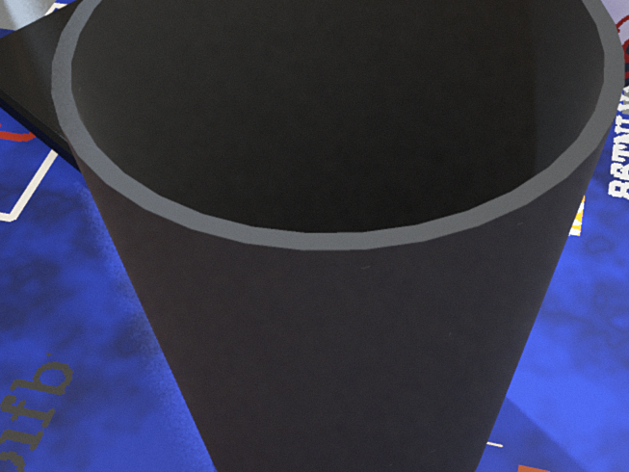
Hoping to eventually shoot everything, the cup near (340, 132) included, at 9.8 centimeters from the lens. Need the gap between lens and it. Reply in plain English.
The cup near (340, 132) sits 22.7 centimeters from the camera.
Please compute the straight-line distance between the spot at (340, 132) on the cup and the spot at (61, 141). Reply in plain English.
The segment joining the spot at (340, 132) on the cup and the spot at (61, 141) has a length of 10.3 centimeters.
